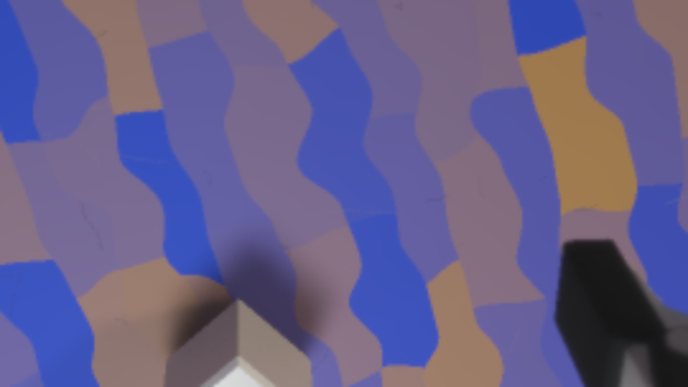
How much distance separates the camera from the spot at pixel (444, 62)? 0.234 m
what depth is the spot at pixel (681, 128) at 0.247 m
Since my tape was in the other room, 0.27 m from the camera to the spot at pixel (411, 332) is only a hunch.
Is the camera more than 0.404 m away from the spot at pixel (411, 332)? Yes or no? no
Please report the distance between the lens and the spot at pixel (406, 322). 0.266 m
